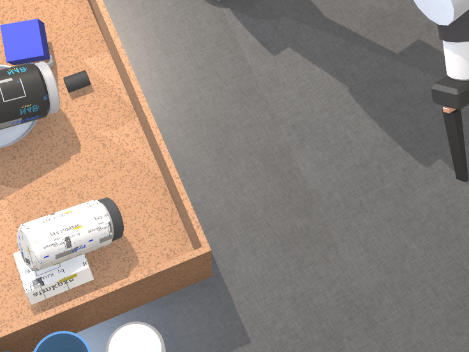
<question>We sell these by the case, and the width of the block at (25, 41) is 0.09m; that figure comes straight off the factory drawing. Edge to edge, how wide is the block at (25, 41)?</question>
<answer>0.09m</answer>
